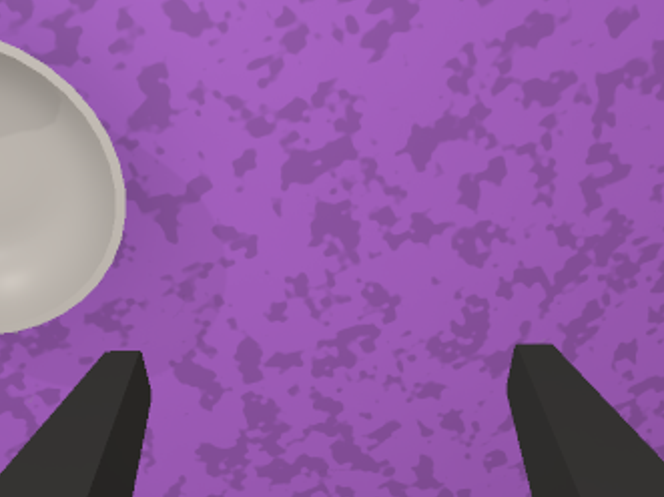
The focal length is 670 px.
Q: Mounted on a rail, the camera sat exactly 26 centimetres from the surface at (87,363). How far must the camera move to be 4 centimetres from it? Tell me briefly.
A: That comes to 22 centimetres.
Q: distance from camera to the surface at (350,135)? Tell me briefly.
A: The depth is 23 centimetres.
